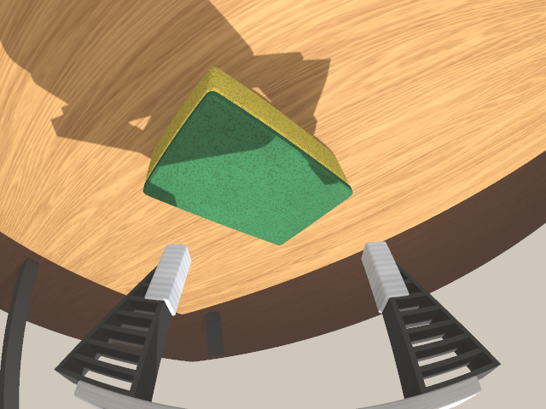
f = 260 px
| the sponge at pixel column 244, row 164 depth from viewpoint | 113mm. |
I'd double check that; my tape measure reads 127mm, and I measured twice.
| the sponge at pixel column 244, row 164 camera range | 127mm. |
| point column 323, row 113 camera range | 157mm. |
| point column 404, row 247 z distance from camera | 2107mm. |
